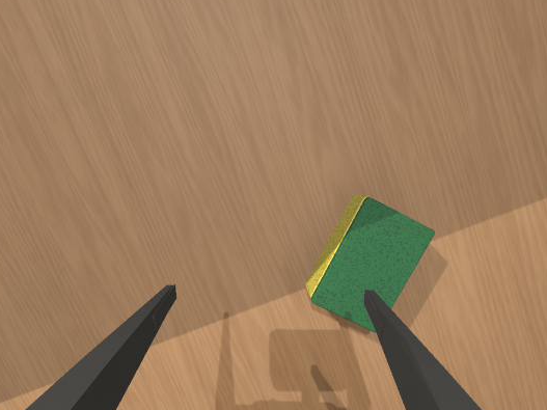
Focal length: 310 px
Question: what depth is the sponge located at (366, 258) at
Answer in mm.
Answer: Roughly 229 mm.

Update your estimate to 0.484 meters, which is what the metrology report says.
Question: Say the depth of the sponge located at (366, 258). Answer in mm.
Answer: From what you told me, 484 mm.

